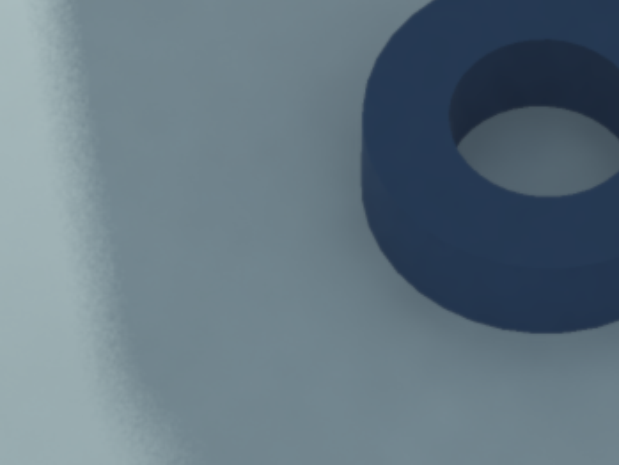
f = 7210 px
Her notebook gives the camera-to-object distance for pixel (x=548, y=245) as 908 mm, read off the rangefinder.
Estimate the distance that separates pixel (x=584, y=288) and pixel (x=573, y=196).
12 mm.
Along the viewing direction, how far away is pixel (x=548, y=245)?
908 mm.
